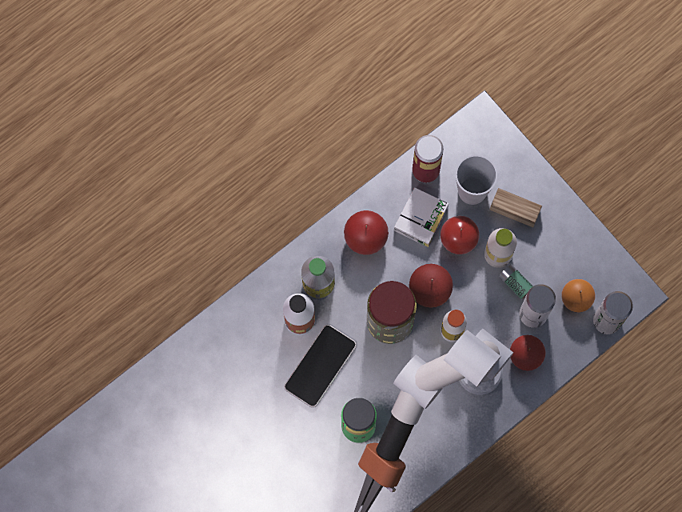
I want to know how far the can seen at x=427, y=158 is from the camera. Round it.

Its depth is about 3 metres.

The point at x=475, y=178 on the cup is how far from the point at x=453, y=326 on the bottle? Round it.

I get 0.3 metres.

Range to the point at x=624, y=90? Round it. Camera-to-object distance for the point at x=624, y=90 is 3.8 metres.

Depth: 3.8 metres.

